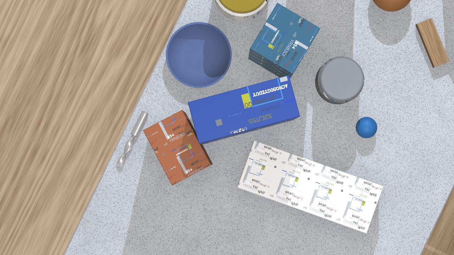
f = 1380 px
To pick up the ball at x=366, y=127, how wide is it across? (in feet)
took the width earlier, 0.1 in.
About 0.1 ft, going by the photo. Is 0.1 in a typo?
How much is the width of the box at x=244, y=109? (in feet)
0.2 ft
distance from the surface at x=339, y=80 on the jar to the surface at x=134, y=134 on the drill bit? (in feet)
1.1 ft
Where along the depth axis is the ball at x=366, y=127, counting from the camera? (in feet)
7 ft
